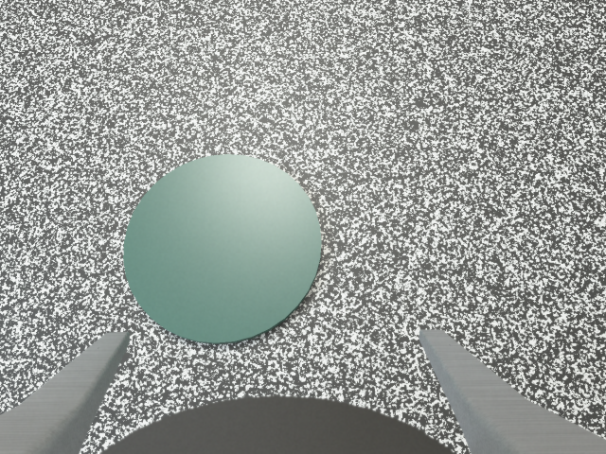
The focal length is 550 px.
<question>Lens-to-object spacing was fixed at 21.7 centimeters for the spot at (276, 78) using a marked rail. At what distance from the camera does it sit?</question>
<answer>21.7 centimeters</answer>
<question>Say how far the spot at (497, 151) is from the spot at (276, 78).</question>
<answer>approx. 8.9 centimeters</answer>
